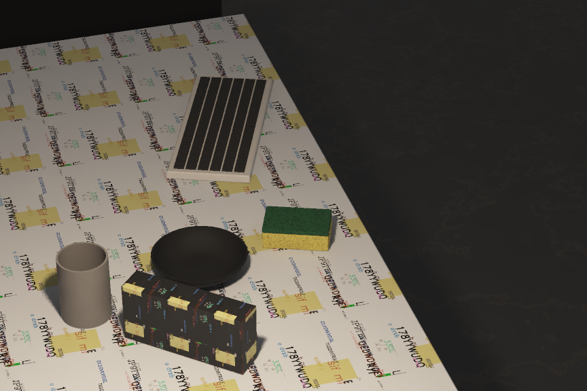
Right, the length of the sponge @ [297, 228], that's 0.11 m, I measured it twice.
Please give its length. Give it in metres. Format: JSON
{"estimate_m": 0.11}
